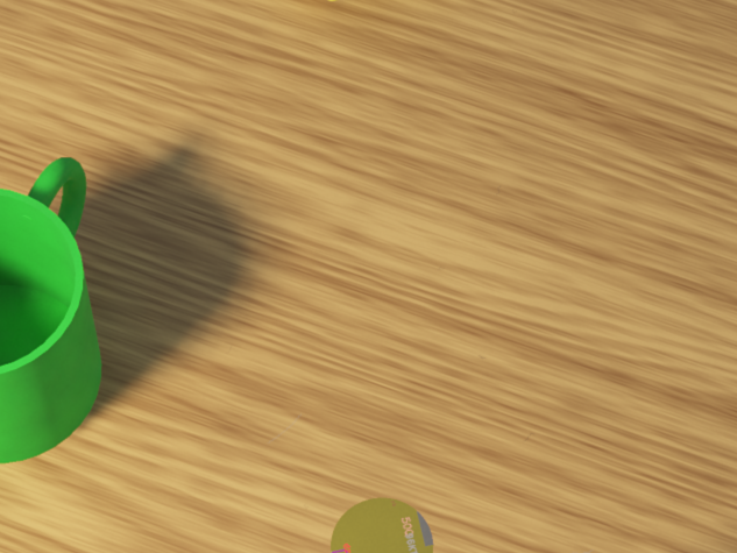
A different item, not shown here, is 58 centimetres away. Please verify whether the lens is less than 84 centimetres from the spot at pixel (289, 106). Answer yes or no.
no
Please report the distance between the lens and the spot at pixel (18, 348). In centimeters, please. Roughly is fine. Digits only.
116
